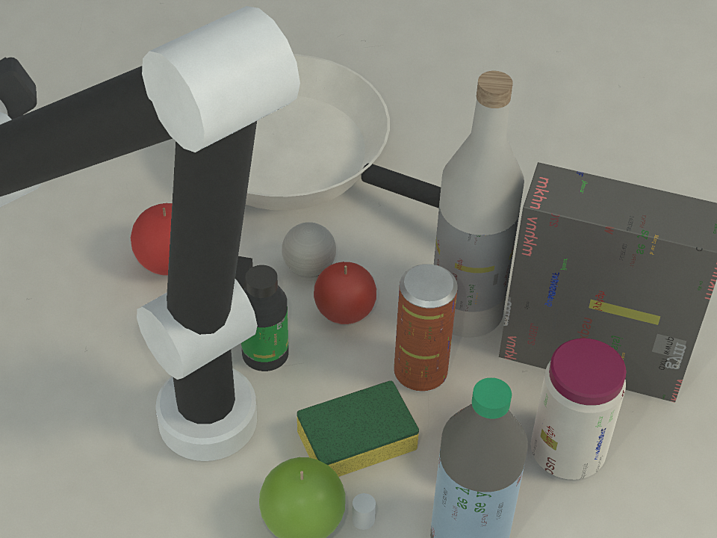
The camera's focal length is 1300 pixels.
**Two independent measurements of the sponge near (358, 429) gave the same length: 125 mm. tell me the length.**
125 mm

